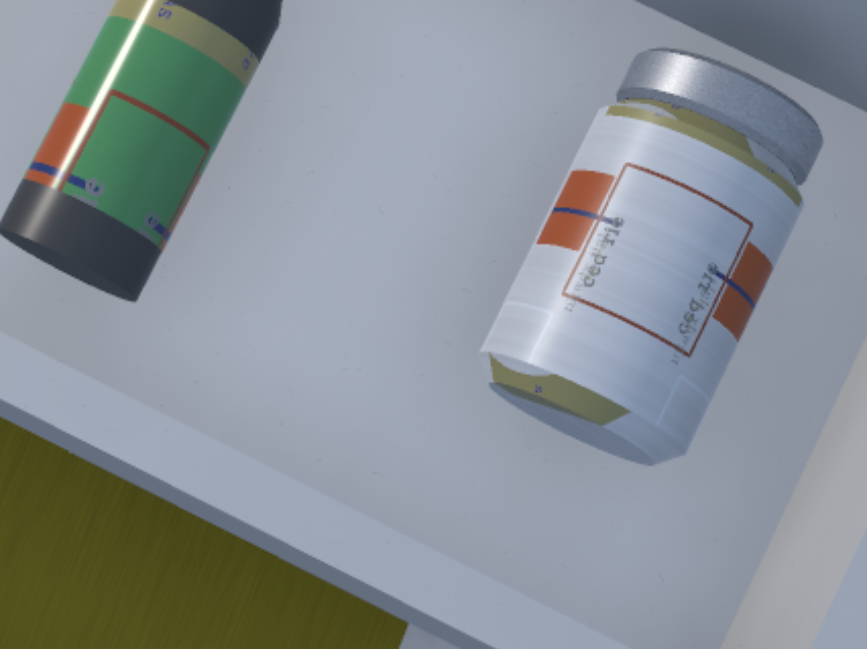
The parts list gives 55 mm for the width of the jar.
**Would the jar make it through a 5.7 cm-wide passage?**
Yes

